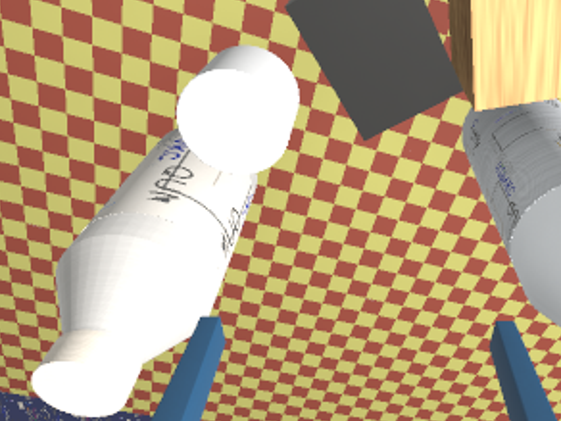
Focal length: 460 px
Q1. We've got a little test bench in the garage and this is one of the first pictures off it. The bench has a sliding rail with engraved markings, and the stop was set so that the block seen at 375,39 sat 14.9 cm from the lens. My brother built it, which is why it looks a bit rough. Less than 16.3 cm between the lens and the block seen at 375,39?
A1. yes

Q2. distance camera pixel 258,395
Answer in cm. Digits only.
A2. 31.6

